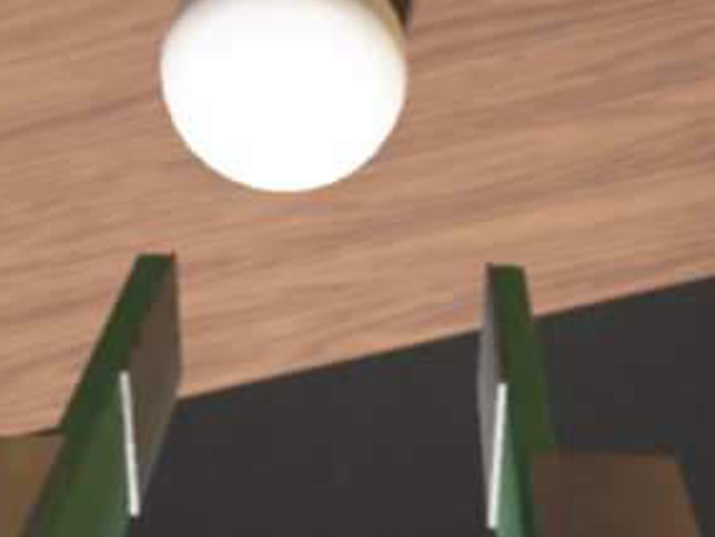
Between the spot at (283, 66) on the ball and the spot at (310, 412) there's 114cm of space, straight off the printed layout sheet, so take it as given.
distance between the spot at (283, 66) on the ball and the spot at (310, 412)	114cm
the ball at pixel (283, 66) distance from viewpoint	27.3cm
